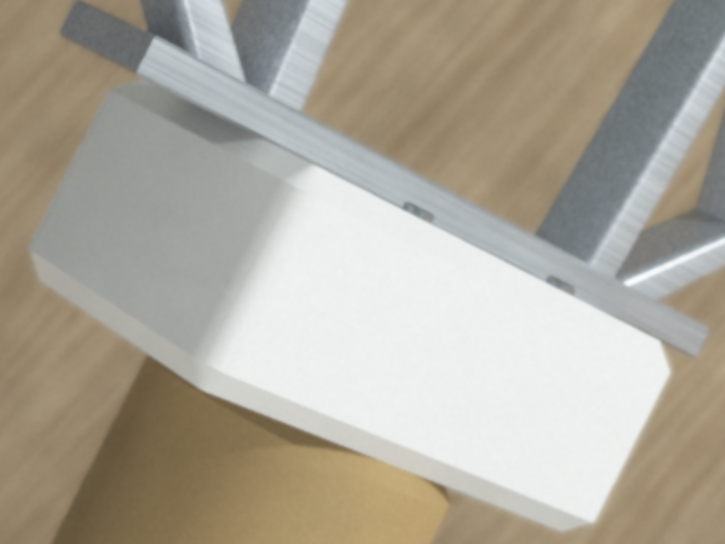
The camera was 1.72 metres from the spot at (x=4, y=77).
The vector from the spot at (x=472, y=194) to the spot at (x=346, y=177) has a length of 1.26 metres.
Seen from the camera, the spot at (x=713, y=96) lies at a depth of 0.51 metres.
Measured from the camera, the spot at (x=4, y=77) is 1.72 metres away.
